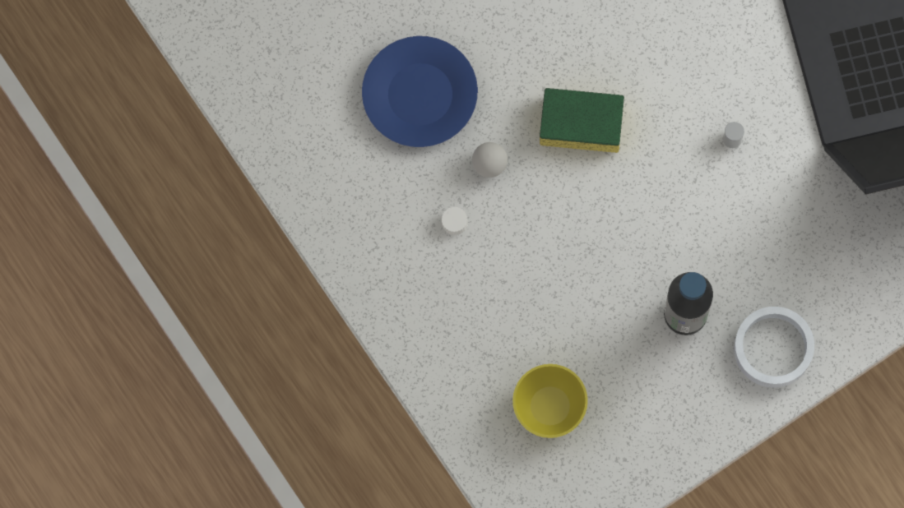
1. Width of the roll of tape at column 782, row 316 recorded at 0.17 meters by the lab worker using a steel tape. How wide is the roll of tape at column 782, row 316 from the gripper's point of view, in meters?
You said it's 0.17 metres.
